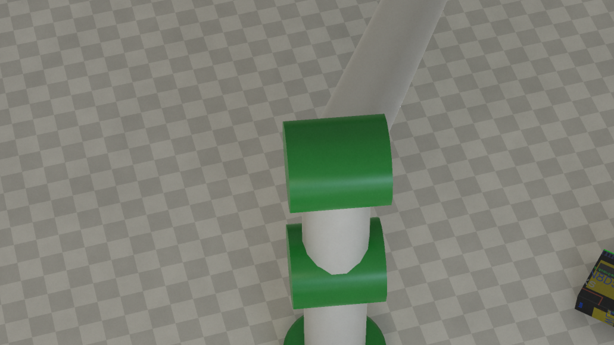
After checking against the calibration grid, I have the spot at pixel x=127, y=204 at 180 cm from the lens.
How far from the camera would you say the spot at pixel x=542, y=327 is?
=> Roughly 169 cm.
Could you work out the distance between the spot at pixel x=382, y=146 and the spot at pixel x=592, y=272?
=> Roughly 46 cm.
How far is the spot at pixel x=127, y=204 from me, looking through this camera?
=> 180 cm.
